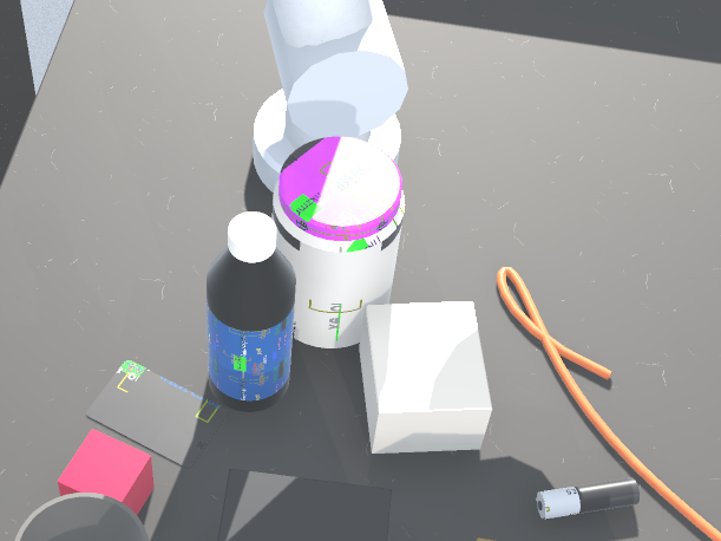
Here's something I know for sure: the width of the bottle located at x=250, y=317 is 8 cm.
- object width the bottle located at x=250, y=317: 8 cm.
